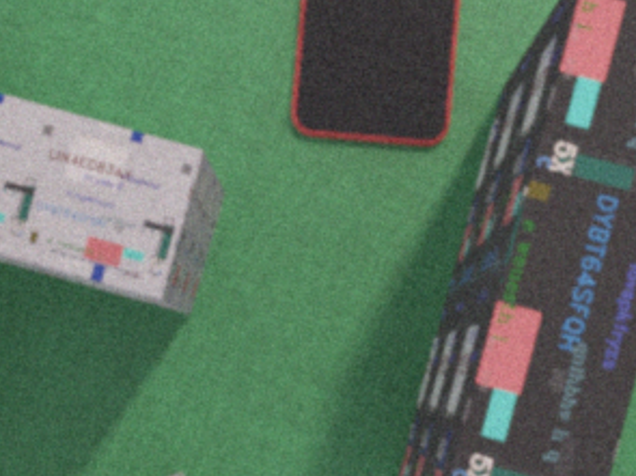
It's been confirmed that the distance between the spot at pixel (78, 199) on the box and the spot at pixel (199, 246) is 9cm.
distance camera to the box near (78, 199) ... 56cm
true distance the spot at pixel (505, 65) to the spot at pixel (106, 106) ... 15cm
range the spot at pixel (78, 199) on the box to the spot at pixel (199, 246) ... 9cm
